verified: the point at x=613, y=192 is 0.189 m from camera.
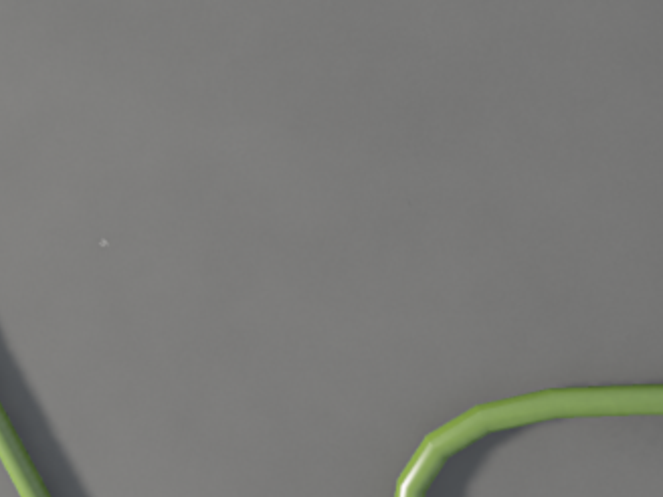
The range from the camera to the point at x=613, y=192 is 0.189 m.
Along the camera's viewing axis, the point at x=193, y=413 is 0.193 m out.
